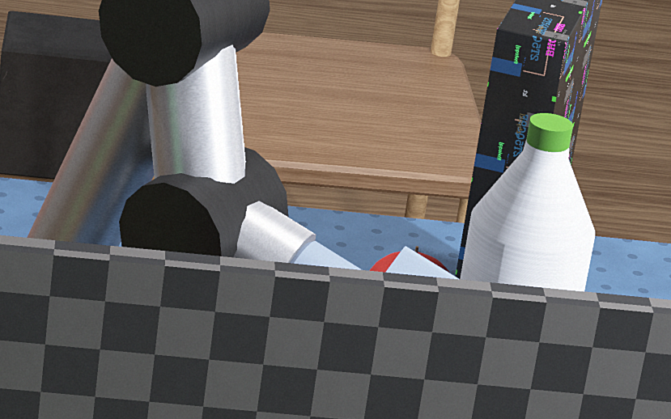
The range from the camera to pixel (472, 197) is 2.06 metres.
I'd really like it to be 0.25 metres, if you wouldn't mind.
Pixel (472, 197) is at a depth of 2.06 metres.
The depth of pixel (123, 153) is 1.84 metres.
